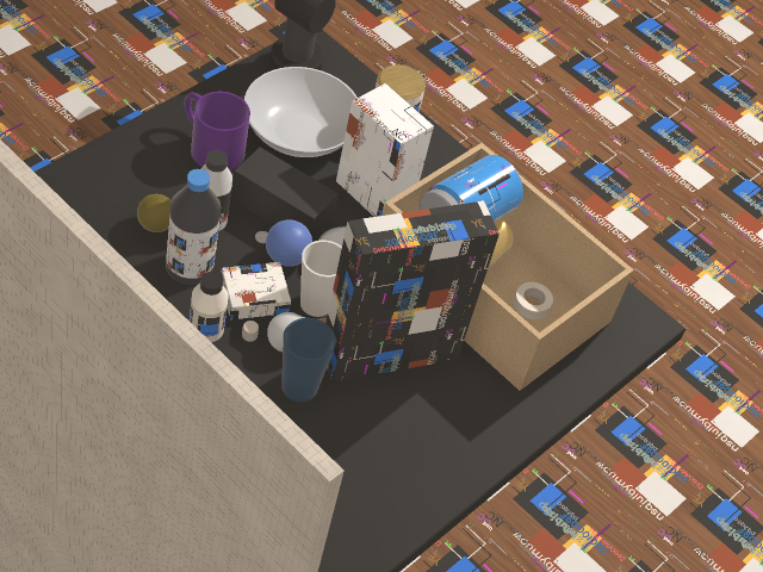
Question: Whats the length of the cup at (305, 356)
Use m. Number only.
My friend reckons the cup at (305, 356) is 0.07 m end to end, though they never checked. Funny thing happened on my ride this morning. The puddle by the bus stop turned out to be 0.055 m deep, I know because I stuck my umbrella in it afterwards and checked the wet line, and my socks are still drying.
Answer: 0.11

